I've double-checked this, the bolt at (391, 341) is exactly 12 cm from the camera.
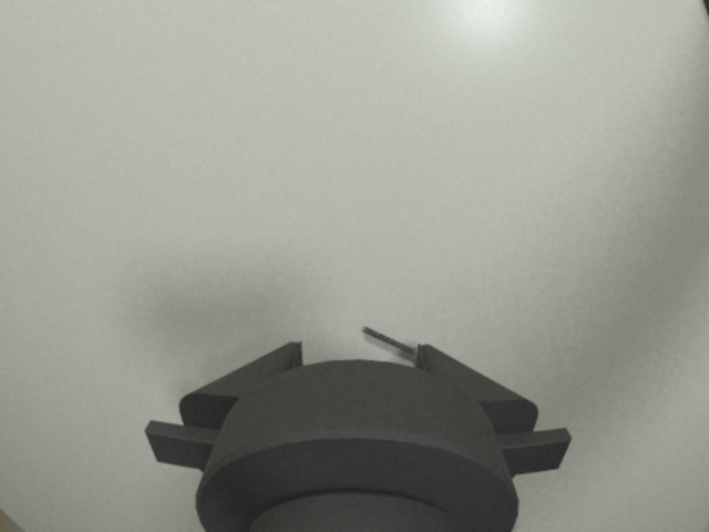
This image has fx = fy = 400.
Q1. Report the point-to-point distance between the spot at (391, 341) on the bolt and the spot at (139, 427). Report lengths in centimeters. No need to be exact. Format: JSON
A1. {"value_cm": 12}

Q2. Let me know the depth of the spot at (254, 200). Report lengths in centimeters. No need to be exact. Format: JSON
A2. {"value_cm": 11}

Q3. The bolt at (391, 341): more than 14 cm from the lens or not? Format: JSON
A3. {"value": false}

